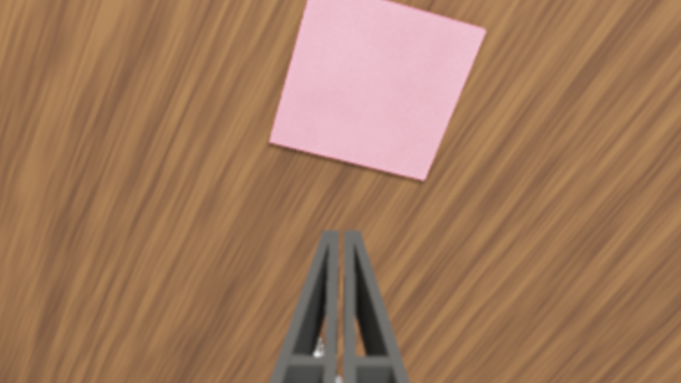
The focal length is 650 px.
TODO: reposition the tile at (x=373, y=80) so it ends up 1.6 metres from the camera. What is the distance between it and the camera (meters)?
Roughly 0.225 meters

